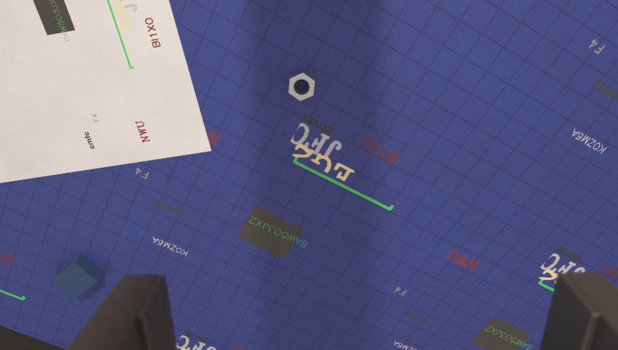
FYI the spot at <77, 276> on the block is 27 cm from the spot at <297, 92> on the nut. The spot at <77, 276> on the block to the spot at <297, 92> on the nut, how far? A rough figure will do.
27 cm.
